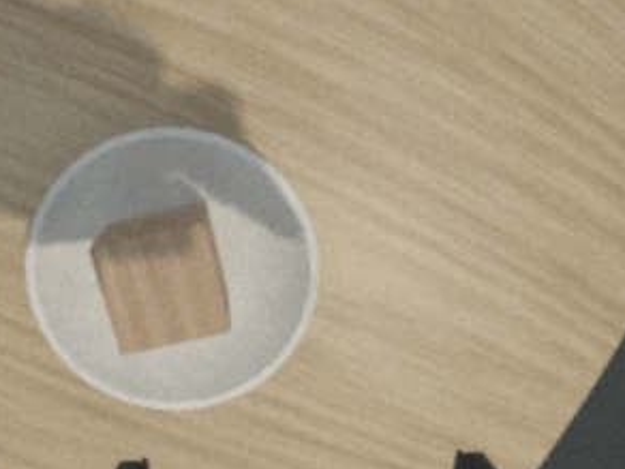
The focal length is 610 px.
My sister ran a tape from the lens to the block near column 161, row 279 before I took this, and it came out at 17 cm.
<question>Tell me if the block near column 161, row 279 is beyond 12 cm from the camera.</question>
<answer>Yep</answer>
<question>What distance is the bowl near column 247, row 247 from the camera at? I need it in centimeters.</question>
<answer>Around 21 cm</answer>
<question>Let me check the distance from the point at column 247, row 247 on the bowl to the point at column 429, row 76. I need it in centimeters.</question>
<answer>Around 9 cm</answer>
